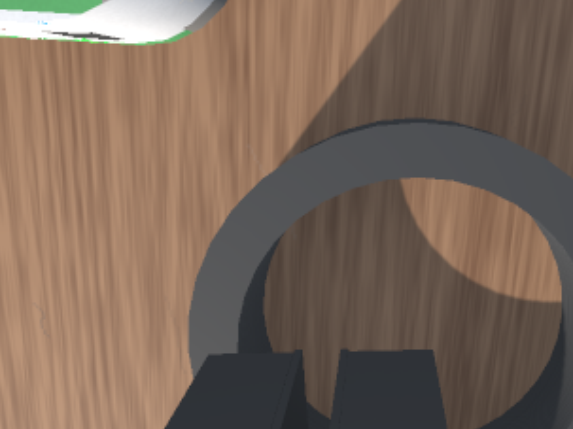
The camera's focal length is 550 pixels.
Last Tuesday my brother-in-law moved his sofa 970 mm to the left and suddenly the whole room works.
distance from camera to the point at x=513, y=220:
127 mm
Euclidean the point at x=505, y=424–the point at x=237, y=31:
116 mm
